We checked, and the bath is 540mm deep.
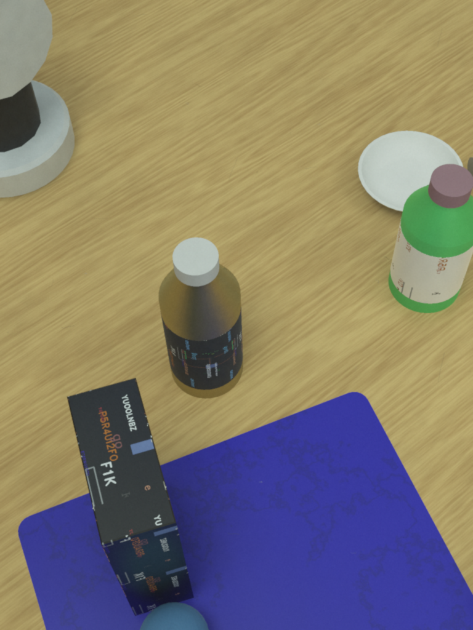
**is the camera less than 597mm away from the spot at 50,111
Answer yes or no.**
No.

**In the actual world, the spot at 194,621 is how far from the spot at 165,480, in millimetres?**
Approx. 121mm.

